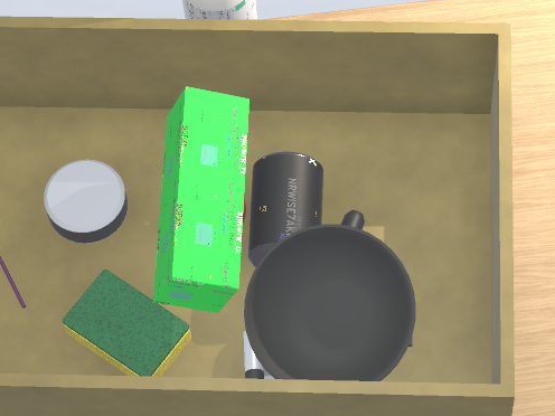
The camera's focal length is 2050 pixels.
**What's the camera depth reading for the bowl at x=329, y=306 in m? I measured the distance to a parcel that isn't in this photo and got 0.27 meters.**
2.02 m

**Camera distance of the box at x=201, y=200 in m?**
2 m

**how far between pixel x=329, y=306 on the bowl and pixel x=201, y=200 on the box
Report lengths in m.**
0.16 m

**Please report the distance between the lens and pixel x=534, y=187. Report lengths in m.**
2.16 m

